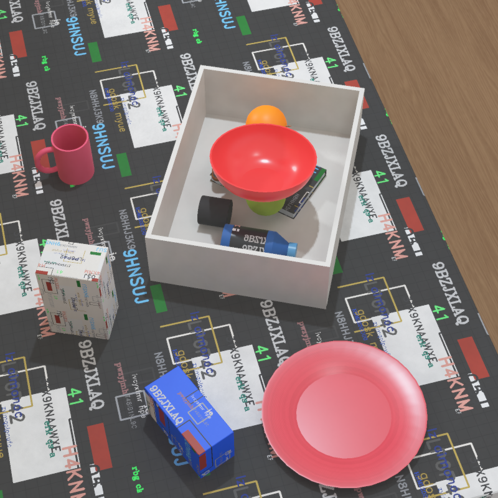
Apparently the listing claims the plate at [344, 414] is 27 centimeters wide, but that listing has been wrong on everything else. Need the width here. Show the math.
Depth ≈ 173.1 cm
Endpoints: (262, 414), (426, 414)
Apparent span = 426 − 262 = 164 px
Focal length ≈ 1120 px
Actual span = depth × apparent span ÷ focal length = 173.1 × 164 ÷ 1120 = 25.3 cm
